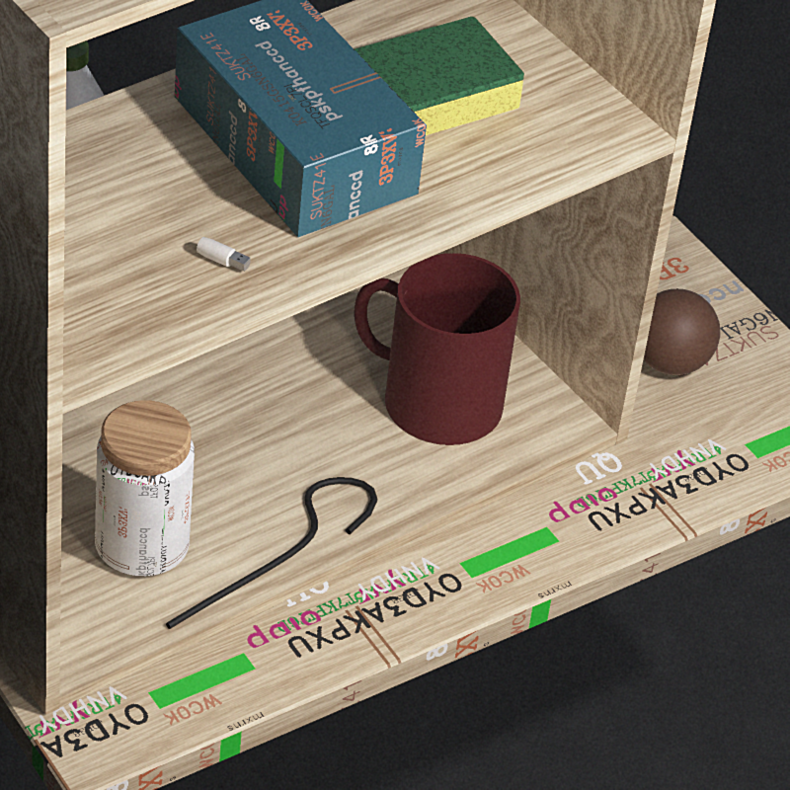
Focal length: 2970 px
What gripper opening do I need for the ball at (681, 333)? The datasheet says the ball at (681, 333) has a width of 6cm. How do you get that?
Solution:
Real size = 6.0 cm (given)
Answer: 6.0 cm
